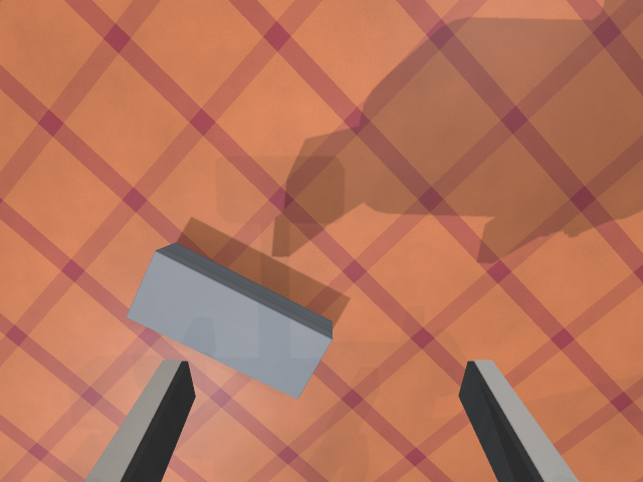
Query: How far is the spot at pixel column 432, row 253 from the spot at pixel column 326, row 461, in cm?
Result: 15 centimetres
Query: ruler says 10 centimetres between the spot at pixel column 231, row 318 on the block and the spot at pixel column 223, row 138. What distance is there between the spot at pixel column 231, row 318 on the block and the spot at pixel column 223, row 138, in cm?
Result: 10 centimetres
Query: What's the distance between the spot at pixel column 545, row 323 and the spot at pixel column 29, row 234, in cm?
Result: 32 centimetres
